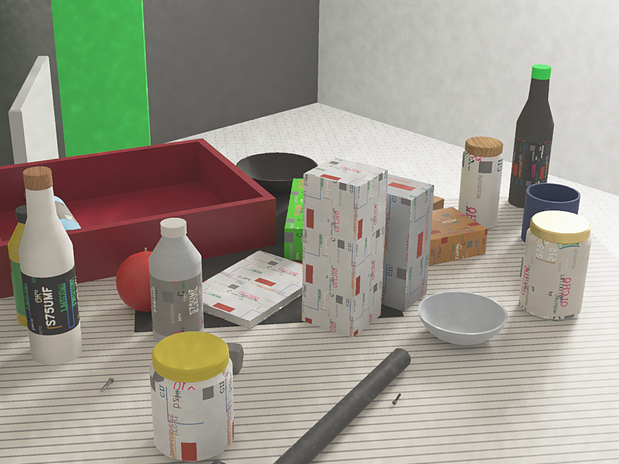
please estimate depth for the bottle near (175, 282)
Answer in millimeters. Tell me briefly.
Relative to the camera, the bottle near (175, 282) sits at a depth of 1123 mm.
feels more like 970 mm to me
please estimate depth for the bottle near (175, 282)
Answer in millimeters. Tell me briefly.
The bottle near (175, 282) has a depth from the camera of 1123 mm.
